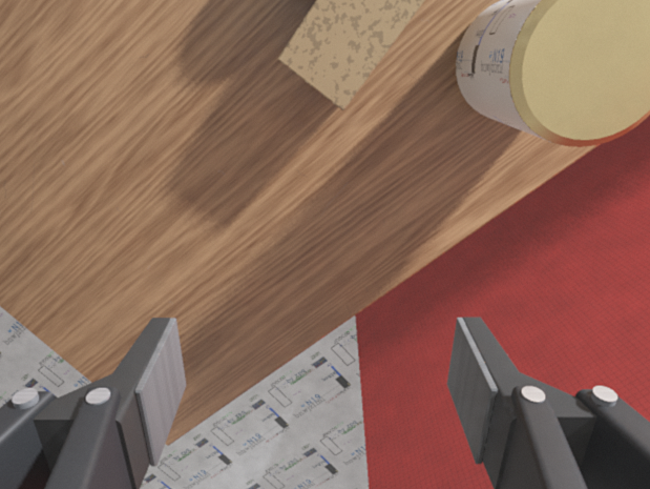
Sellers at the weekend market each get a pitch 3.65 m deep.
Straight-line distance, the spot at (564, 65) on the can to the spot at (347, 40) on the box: 0.11 m.
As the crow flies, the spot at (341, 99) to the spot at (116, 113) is 0.16 m.
